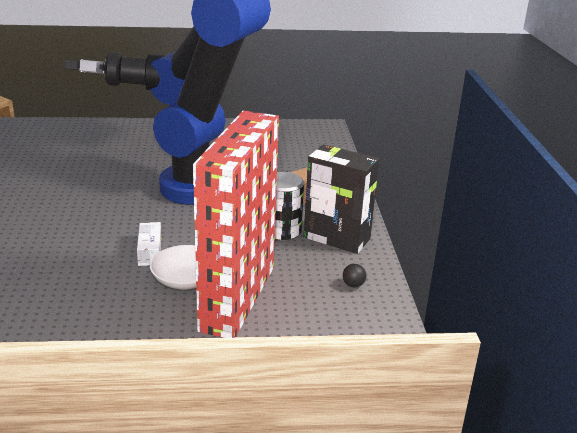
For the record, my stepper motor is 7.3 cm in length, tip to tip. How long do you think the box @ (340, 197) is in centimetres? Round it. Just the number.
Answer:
18
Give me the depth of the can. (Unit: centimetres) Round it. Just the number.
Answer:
132
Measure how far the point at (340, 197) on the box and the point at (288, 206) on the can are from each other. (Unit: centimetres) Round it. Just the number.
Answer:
9
